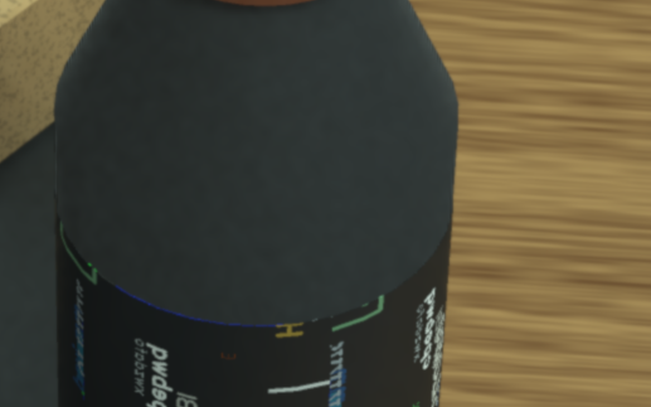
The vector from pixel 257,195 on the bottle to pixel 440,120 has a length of 2.8 cm.
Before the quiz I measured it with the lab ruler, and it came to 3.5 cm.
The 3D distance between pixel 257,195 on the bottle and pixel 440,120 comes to 3.5 cm.
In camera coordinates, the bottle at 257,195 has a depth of 61.3 cm.
